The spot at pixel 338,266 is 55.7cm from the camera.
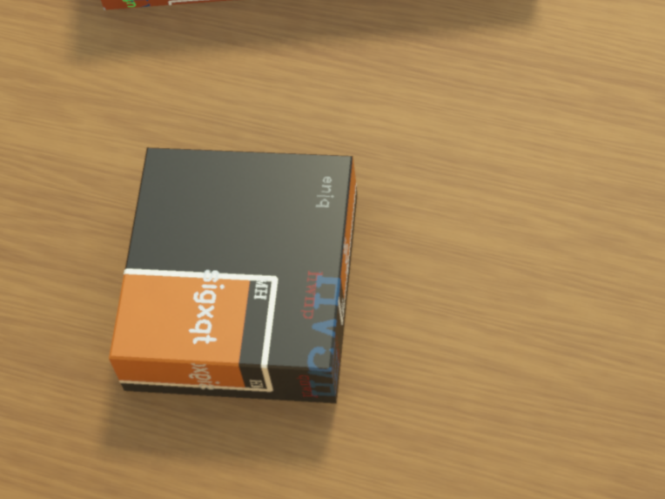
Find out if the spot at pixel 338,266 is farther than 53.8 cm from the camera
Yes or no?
yes
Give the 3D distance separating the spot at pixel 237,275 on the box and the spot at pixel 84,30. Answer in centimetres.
16 cm
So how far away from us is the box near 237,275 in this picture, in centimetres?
55.8 cm
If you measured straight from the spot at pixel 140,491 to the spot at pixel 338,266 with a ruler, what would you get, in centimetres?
10.8 cm
